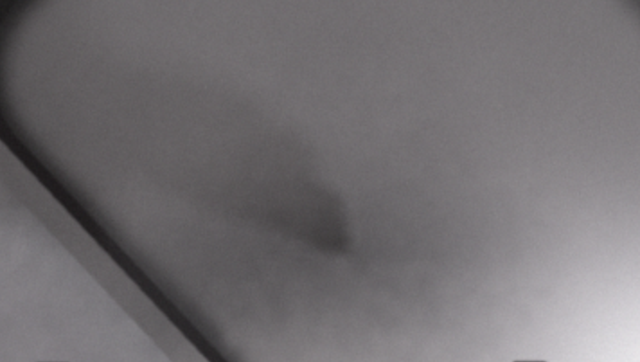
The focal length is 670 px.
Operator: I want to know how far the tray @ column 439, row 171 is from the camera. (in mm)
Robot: roughly 190 mm
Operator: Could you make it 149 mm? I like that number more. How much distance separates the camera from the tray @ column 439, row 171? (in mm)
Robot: roughly 190 mm
